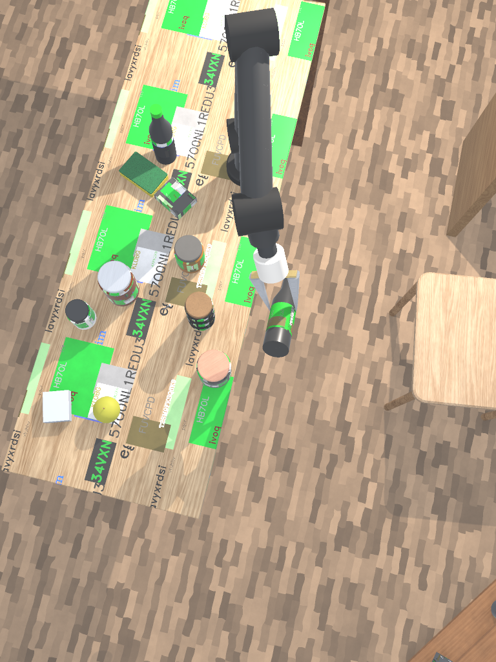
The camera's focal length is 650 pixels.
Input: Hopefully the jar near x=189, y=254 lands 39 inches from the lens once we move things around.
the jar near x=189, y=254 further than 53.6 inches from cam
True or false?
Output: True
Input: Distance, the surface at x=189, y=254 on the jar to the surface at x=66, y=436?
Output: 21.9 inches
